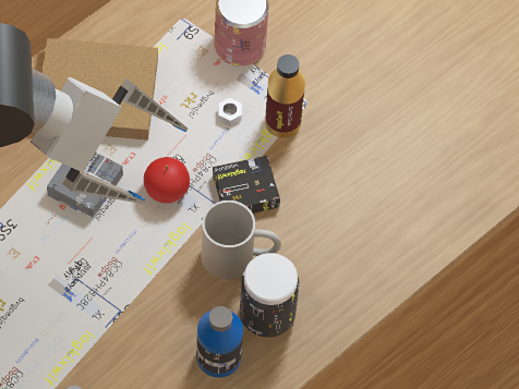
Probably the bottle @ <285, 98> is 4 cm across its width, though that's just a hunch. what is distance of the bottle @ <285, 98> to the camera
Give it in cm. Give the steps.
Real size ≈ 4.9 cm
Opposite edges: (267, 94), (303, 97)
Apparent size = √((303 - 267)² + (97 - 94)²) = 36 px
Focal length ≈ 2260 px
Distance from the camera = focal length · real size / apparent size = 2260 · 4.9 / 36 = 307.6 cm
